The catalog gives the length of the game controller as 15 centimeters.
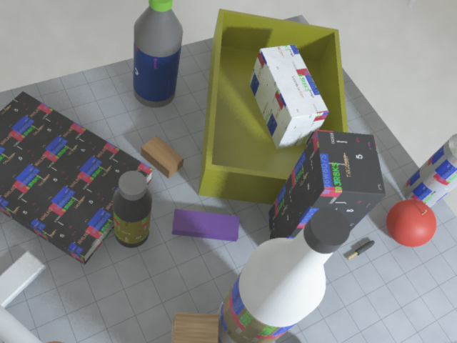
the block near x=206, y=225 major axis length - 8.8 centimeters.
